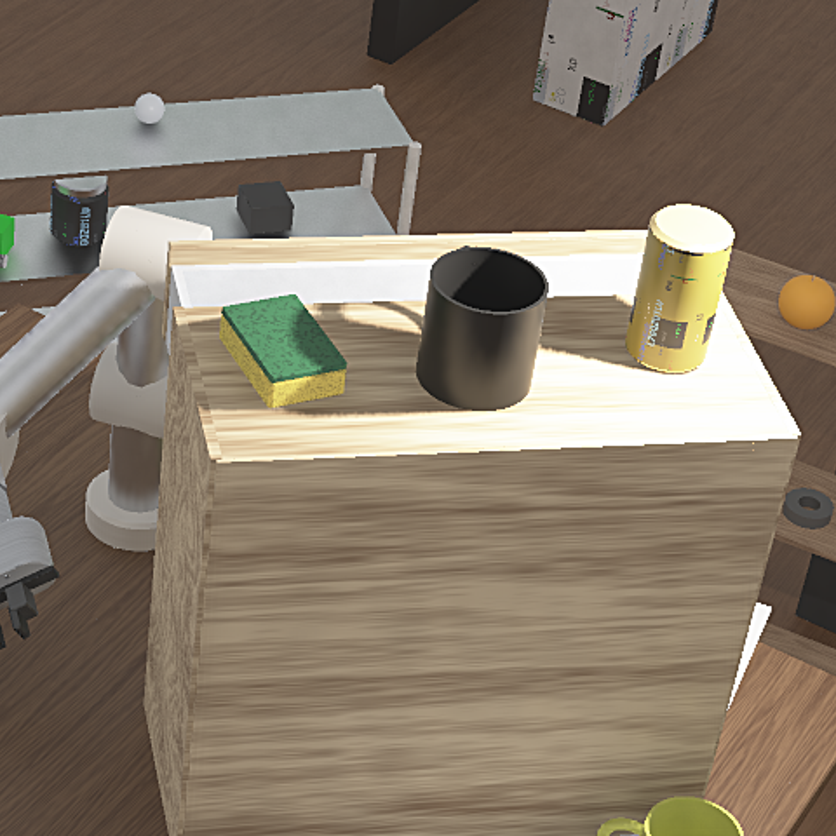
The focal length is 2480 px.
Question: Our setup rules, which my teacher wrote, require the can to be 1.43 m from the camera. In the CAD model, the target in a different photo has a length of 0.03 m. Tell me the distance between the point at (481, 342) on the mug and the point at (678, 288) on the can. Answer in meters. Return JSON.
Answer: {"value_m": 0.17}

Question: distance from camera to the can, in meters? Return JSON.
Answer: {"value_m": 1.93}

